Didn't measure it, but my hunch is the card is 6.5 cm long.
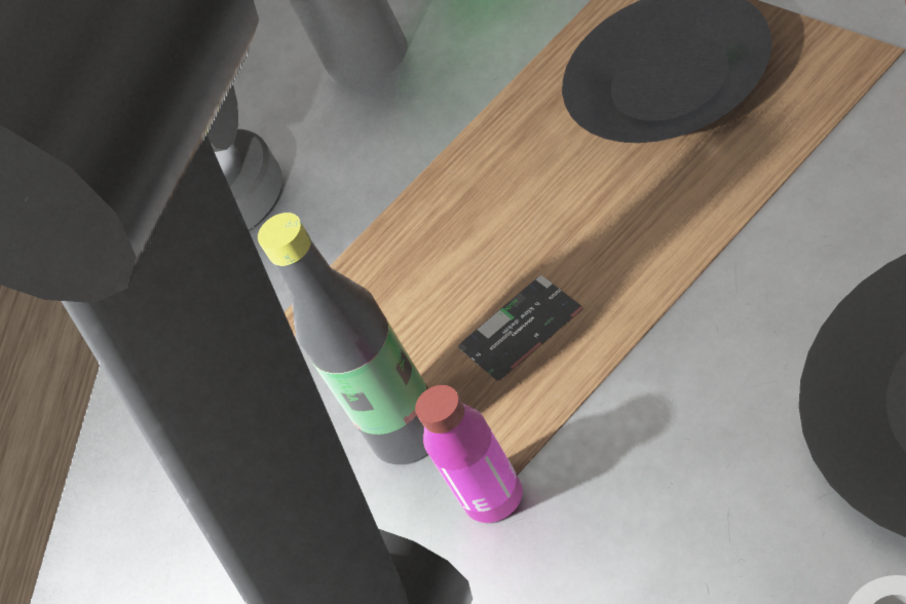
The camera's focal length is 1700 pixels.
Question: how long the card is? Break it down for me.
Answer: Distance ≈ 128.3 cm
Opposite edges: (477, 363), (562, 291)
Size in pixels = √((562 - 477)² + (363 - 291)²) = 111 px
Actual size = distance × size in pixels / focal length = 128.3 × 111 / 1700 = 8.4 cm
